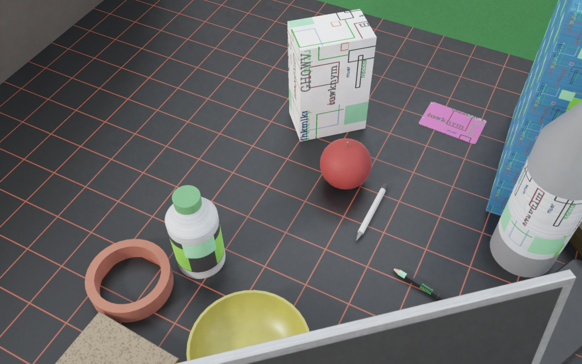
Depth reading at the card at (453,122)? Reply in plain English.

84.2 cm or so.

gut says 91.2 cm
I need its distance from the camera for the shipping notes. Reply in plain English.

Its depth is about 84.2 cm.

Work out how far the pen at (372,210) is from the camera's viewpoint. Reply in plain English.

Somewhere near 73.5 cm.

